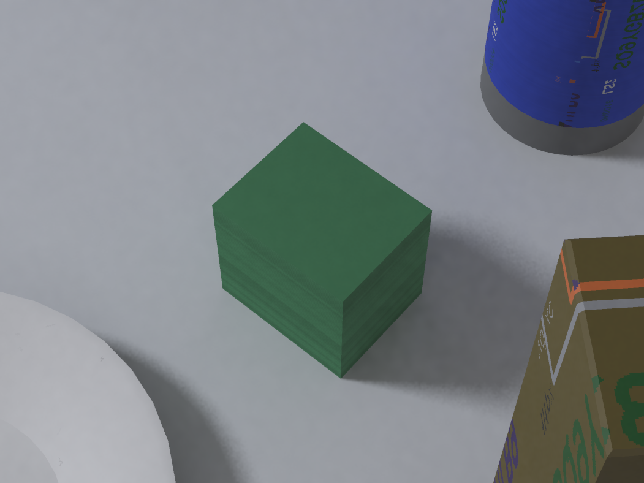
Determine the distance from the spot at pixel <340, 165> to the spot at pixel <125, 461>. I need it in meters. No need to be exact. 0.1
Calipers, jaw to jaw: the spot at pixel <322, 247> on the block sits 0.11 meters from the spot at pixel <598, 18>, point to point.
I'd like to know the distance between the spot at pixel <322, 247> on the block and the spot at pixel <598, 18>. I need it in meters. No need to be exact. 0.11
